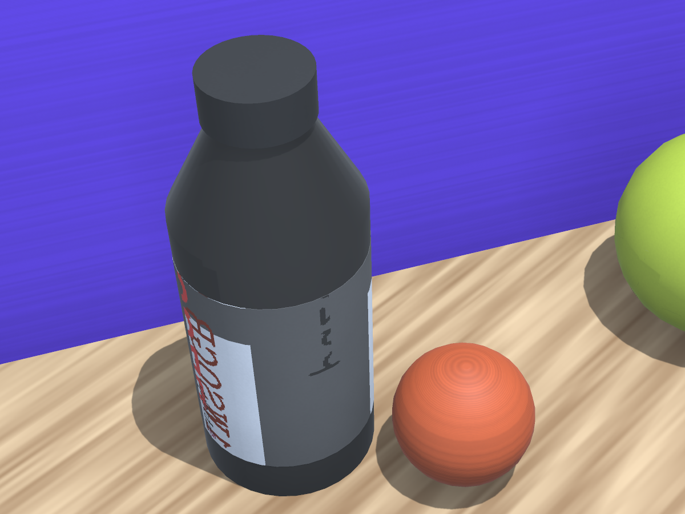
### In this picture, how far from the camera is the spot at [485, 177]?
0.396 m

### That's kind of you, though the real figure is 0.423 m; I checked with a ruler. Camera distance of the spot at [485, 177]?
0.423 m

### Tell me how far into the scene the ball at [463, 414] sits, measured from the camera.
0.335 m

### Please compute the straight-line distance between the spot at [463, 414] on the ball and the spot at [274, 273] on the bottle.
0.08 m

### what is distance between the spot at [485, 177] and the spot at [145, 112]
0.135 m

